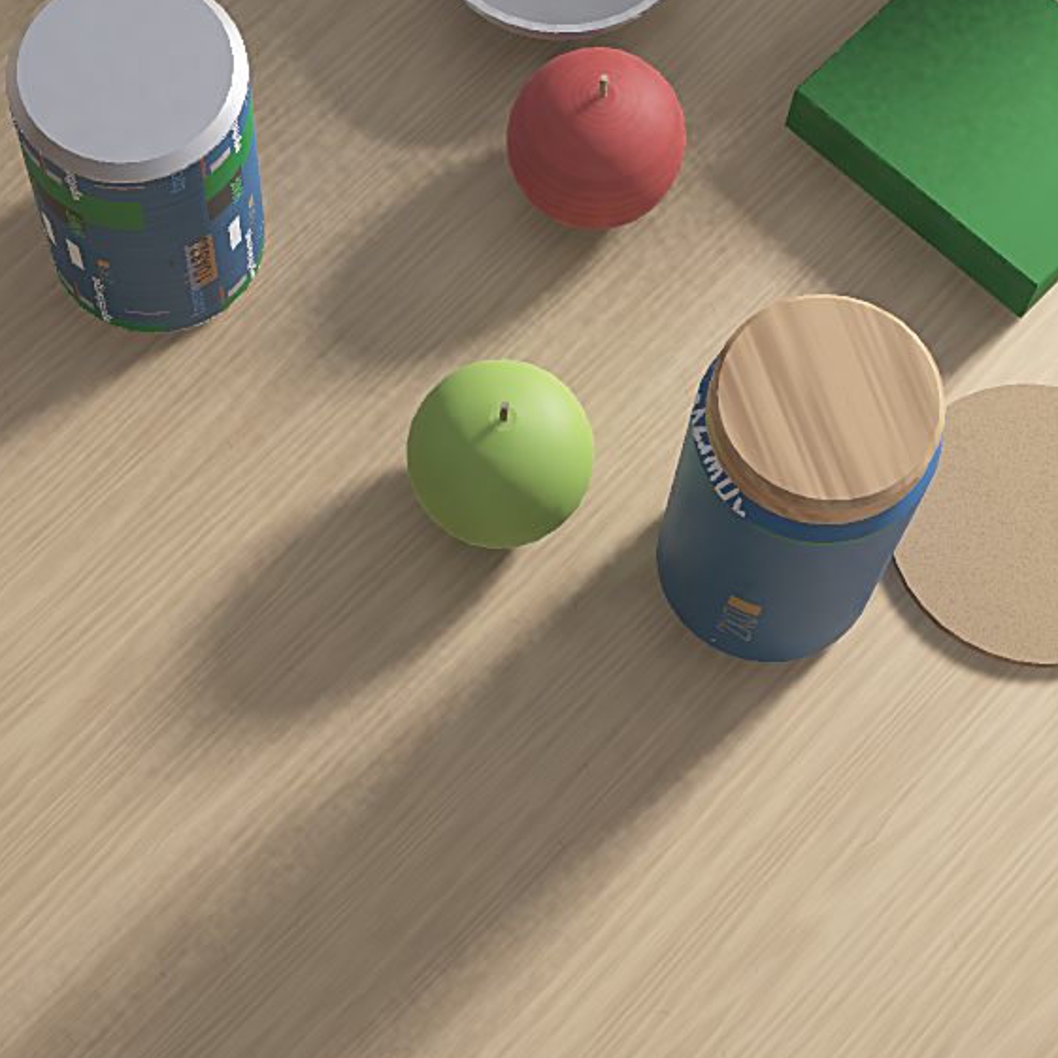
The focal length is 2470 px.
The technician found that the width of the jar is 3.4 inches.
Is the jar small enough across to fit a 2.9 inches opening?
no

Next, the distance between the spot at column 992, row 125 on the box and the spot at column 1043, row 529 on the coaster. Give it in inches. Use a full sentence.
The spot at column 992, row 125 on the box and the spot at column 1043, row 529 on the coaster are 7 inches apart.

